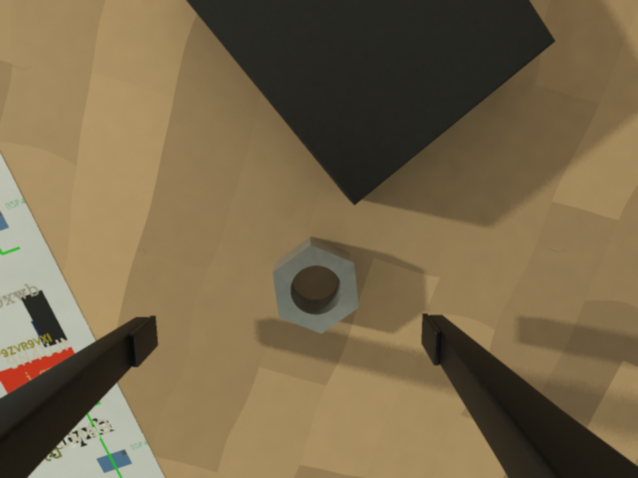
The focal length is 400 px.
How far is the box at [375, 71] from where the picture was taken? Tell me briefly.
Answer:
Close to 12.9 cm.
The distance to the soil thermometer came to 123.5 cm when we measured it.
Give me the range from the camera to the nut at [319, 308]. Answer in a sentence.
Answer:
It's roughly 16.8 cm from the lens.
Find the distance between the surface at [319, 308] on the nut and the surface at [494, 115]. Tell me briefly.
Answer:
Around 10.6 cm.
